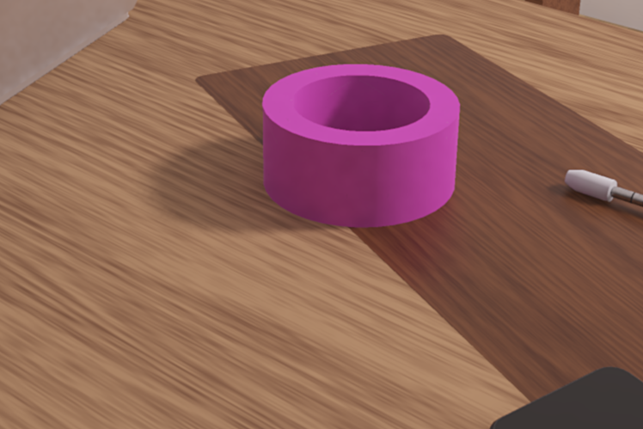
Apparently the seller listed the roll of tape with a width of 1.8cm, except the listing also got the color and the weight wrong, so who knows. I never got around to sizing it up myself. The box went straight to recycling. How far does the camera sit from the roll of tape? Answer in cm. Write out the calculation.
Actual size ≈ 10.4 cm
Opposite edges: (263, 145), (456, 145)
Size in pixels = 456 − 263 = 193 px
Focal length ≈ 1160 px
Distance = focal length × actual size ÷ size in pixels = 1160 × 10.4 ÷ 193 = 62.5 cm
